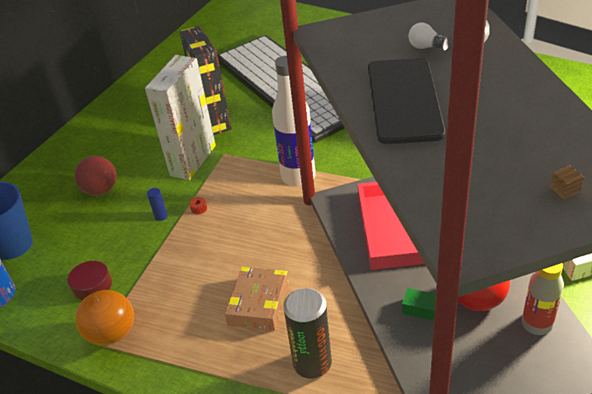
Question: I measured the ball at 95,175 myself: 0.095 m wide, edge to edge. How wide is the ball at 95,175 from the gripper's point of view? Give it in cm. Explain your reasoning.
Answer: Physical size = 9.5 cm (as stated)
So the width is 9.5 cm.
